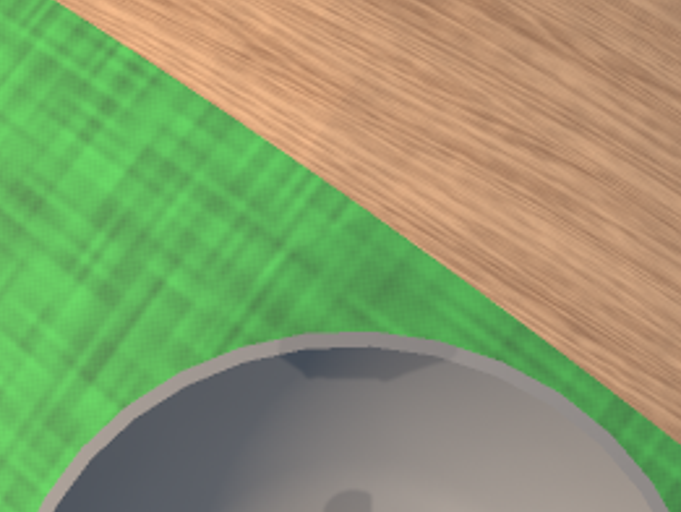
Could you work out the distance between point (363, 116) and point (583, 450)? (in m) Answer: 1.034 m
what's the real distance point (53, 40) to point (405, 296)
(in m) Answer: 0.125 m
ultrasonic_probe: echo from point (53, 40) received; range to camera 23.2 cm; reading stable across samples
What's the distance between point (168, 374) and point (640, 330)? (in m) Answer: 0.986 m
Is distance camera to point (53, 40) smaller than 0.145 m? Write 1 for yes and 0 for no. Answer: 0
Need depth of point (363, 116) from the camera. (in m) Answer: 1.171 m
